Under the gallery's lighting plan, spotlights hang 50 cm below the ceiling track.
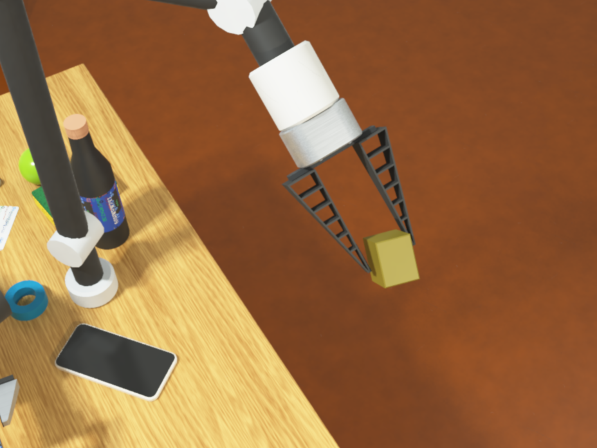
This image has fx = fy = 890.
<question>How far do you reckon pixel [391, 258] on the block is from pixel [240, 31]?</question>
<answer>Close to 27.4 cm.</answer>
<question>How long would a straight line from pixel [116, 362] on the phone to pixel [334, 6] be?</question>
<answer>I get 198.9 cm.</answer>
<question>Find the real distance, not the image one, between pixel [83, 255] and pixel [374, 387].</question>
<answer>I get 102.2 cm.</answer>
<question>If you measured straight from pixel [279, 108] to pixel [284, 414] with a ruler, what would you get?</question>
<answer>I'd say 43.1 cm.</answer>
